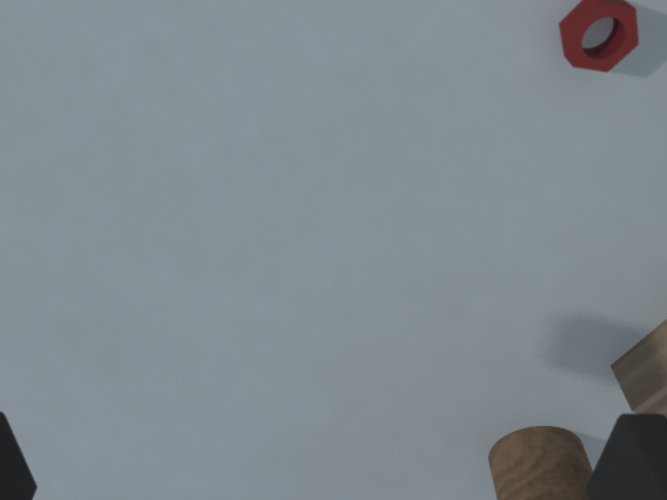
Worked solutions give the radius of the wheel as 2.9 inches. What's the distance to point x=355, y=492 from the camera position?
Estimated at 9.2 inches.
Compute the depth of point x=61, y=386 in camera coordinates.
It's 7.8 inches away.
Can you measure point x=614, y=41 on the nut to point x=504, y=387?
approx 4.4 inches
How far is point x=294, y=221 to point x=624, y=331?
Straight line: 4.1 inches.
